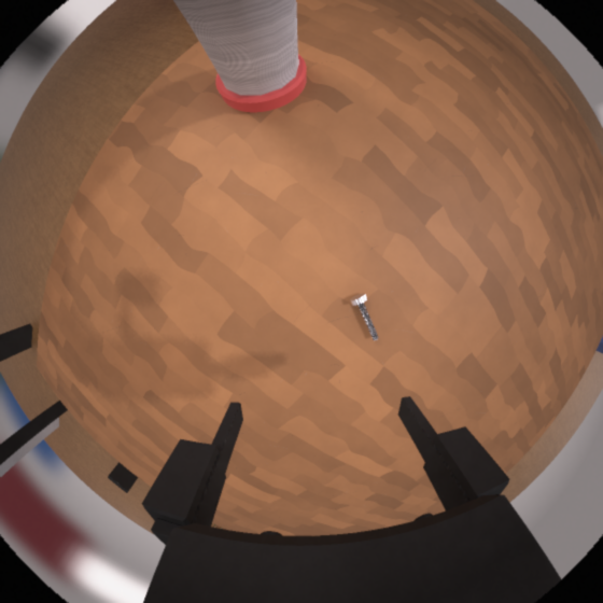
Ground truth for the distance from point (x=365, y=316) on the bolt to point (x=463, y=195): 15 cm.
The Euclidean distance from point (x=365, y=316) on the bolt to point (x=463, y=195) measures 15 cm.
